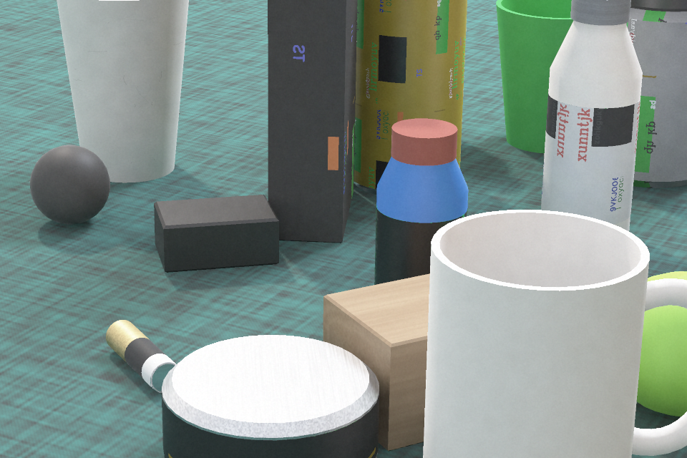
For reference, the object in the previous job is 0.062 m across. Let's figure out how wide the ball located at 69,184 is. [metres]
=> It measures about 0.042 m.
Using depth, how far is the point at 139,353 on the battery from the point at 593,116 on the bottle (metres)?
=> approx 0.272 m
